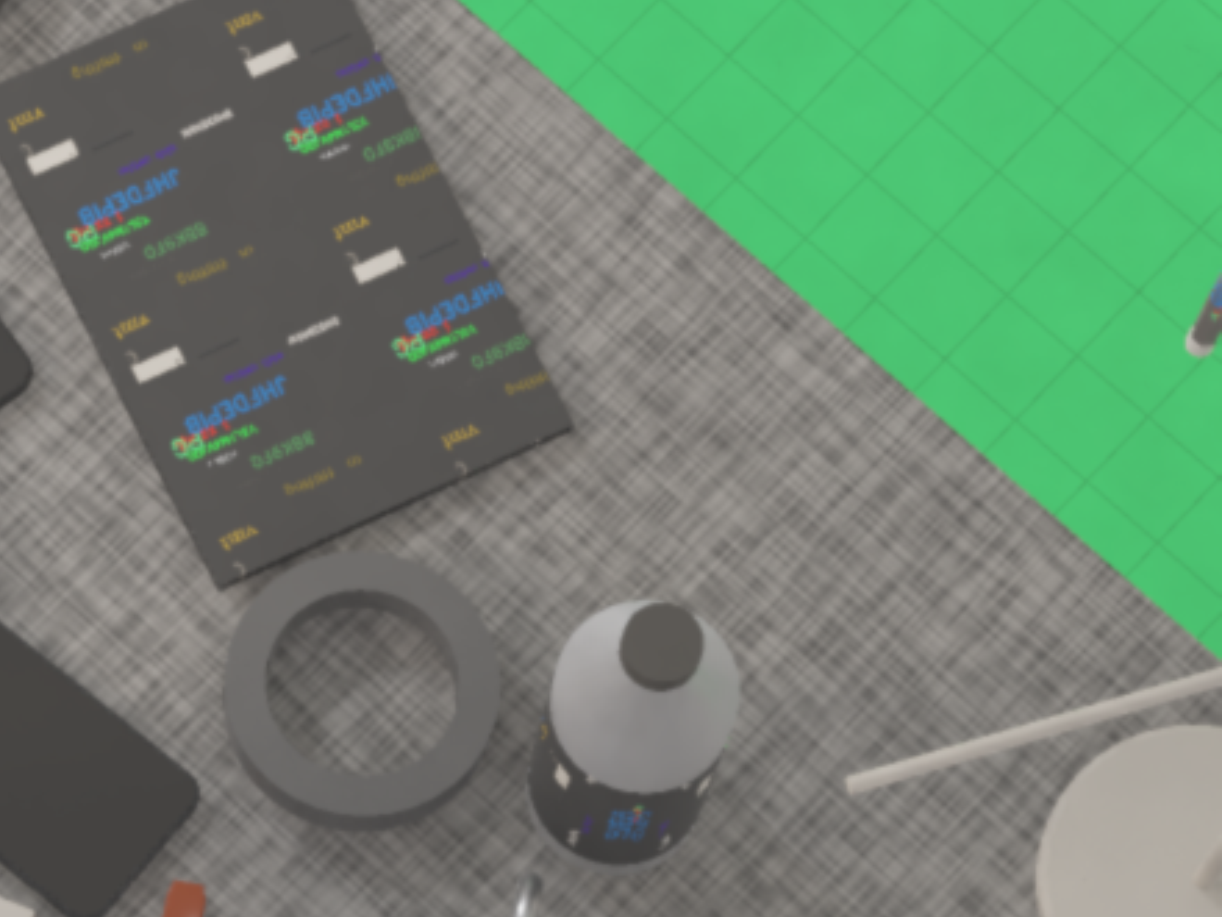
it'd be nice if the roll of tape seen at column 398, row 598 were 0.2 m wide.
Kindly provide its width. In reality, the roll of tape seen at column 398, row 598 is 0.11 m wide.
